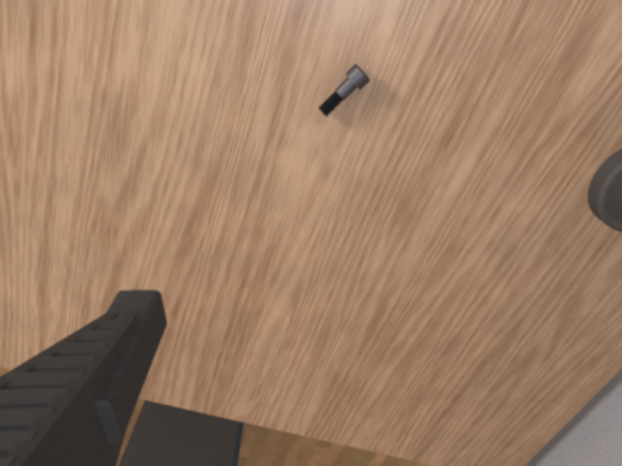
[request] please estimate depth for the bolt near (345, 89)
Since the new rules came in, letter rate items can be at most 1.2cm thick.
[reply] around 35.7cm
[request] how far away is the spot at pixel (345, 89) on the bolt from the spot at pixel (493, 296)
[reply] around 29cm
